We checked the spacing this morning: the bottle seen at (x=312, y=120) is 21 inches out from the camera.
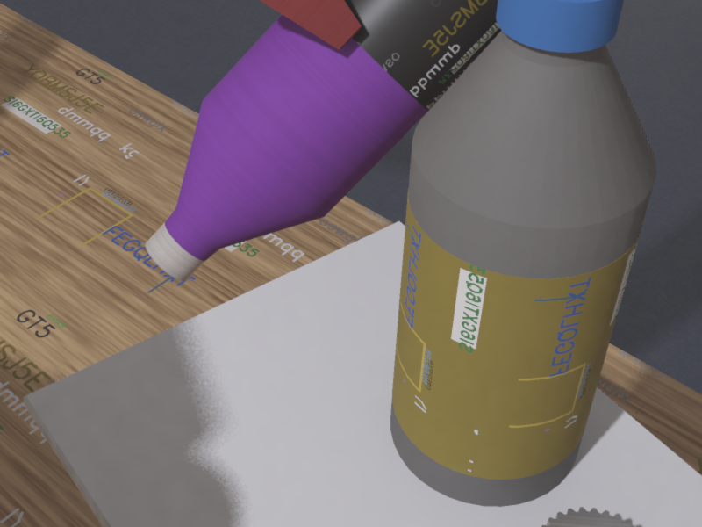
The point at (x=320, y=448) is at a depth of 15.2 inches.
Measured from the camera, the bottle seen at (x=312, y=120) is 21 inches away.
